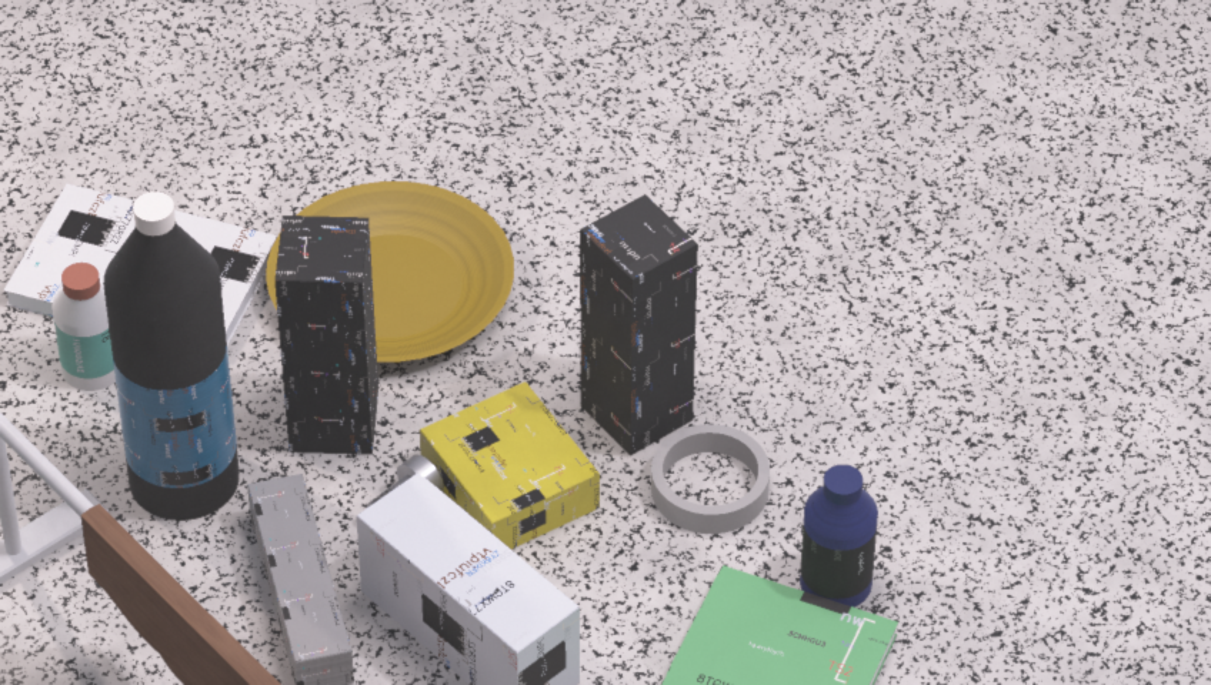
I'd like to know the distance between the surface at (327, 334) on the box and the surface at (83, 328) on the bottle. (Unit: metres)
About 0.22 m
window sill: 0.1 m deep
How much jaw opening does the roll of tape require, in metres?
About 0.09 m
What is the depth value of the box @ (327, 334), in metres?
About 3.17 m
